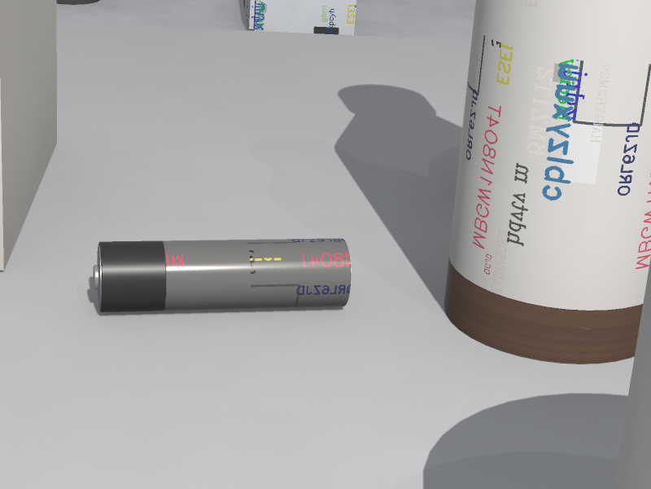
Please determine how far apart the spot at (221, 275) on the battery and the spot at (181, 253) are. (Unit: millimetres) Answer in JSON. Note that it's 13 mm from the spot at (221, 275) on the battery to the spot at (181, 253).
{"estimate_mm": 13}

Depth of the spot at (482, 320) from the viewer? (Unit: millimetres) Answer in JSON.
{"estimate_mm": 404}

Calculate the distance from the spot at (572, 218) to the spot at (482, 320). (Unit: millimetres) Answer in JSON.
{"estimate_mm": 42}

